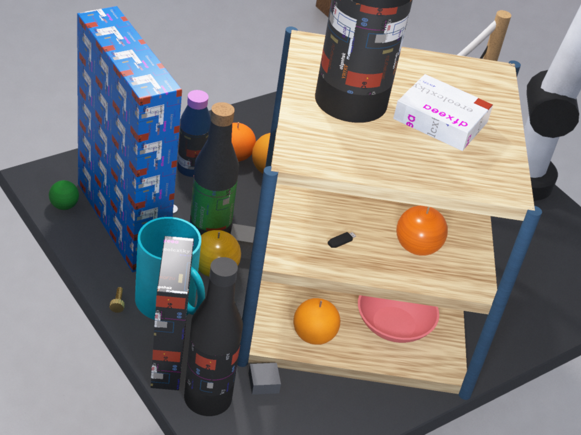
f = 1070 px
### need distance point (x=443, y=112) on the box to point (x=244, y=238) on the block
about 0.39 m

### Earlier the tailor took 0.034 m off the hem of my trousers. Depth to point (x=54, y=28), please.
about 3.022 m

